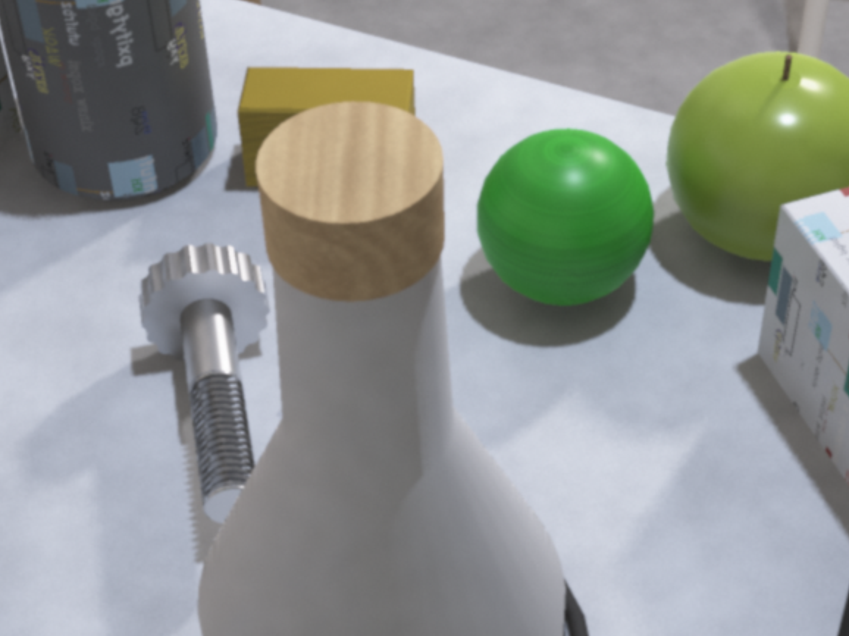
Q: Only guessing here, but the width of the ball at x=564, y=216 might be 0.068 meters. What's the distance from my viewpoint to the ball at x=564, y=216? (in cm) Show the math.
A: True size ≈ 6.5 cm
Edges: (486, 176), (643, 255)
Size in the image = √((643 − 486)² + (255 − 176)²) = 176 px
Focal length ≈ 1760 px
Distance = focal length × true size ÷ size in the image = 1760 × 6.5 ÷ 176 = 65.0 cm
